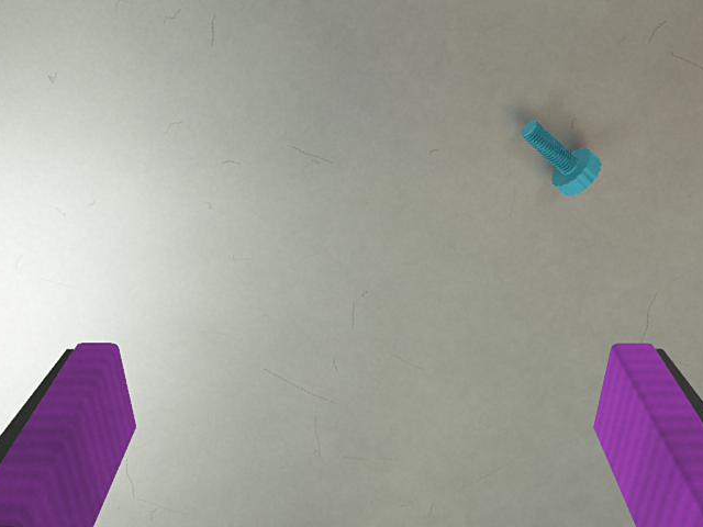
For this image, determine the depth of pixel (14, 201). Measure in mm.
About 202 mm.

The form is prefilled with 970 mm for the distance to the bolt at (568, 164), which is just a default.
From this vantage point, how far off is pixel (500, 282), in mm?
About 222 mm.

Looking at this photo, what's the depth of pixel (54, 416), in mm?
About 98 mm.

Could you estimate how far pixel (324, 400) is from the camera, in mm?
About 244 mm.

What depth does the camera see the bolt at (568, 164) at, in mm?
About 191 mm.

